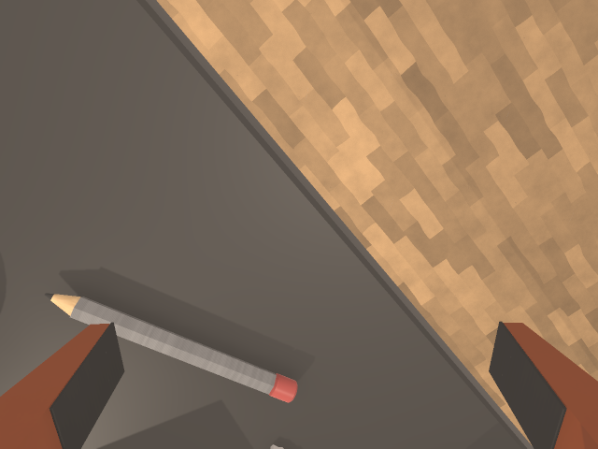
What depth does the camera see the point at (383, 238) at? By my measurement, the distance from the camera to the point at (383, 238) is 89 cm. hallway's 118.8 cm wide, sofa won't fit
89 cm

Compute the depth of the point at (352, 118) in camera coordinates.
80 cm

